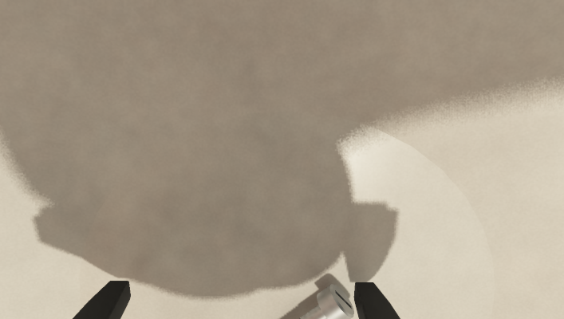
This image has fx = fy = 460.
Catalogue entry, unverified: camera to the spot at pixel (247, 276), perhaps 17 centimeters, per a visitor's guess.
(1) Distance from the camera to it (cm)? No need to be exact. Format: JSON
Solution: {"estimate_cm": 14}
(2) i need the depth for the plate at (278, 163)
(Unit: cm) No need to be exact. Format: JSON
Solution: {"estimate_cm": 13}
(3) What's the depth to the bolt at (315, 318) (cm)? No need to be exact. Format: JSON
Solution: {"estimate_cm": 14}
